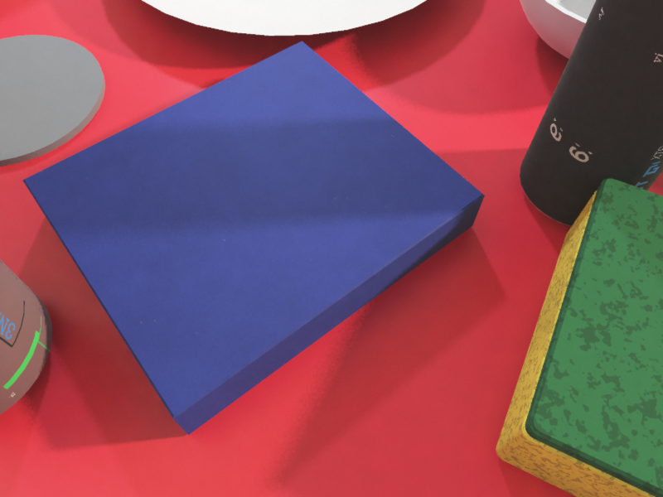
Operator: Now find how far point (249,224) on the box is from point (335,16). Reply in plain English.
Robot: Roughly 15.5 centimetres in a straight line.
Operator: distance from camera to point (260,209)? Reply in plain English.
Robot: Around 22.1 centimetres.
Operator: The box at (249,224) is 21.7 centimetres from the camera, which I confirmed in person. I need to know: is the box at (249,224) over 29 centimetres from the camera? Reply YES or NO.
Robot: NO
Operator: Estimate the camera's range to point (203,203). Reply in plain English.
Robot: Depth: 22.2 centimetres.
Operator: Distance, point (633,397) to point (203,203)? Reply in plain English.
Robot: 16.9 centimetres
